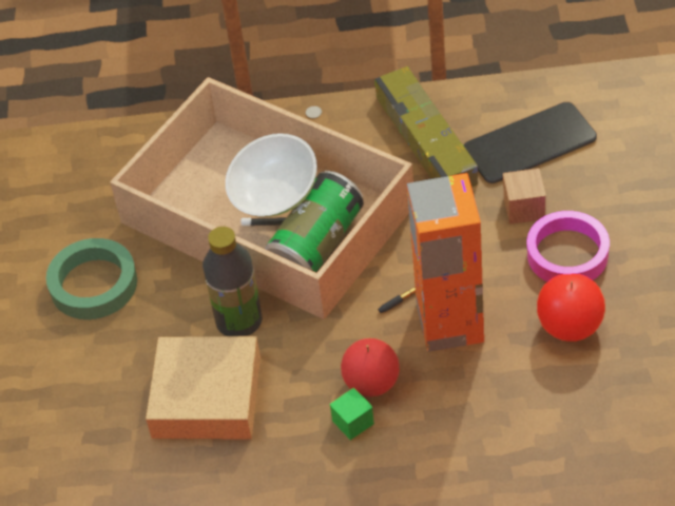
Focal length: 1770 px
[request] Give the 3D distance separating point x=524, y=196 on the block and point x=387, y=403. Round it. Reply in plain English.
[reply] I'd say 0.3 m.
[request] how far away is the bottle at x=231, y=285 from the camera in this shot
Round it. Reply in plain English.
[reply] Approximately 2 m.
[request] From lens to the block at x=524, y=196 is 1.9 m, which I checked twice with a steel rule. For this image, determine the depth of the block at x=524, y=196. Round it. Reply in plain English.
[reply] You said it's 1.9 m.
